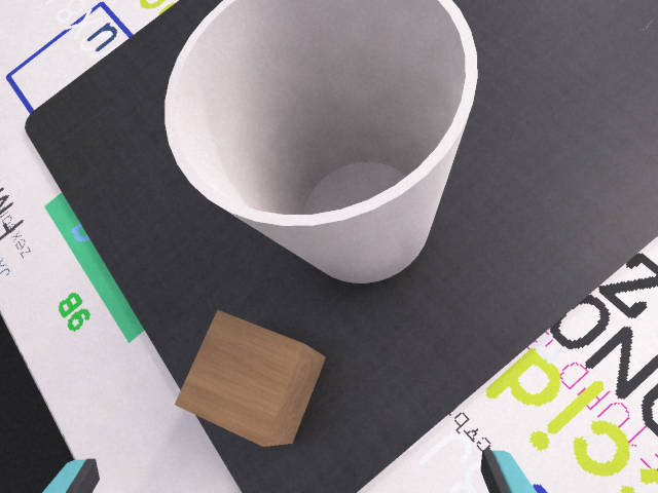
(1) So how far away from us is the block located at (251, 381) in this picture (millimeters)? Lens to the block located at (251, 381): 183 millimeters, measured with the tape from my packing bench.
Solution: 183 millimetres.
